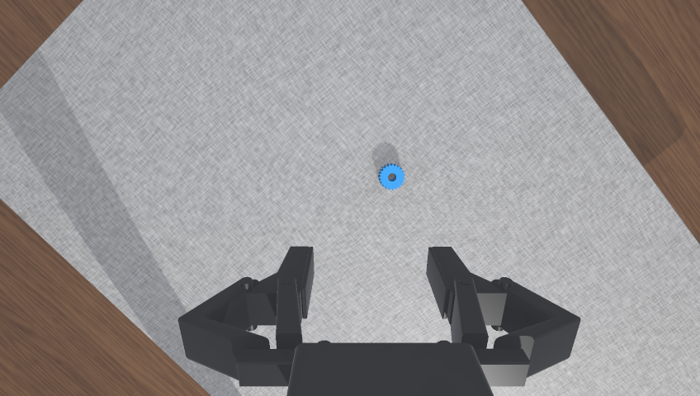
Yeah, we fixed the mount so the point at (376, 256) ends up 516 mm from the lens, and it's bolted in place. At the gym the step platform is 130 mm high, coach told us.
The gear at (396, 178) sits 474 mm from the camera.
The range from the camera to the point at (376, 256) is 516 mm.
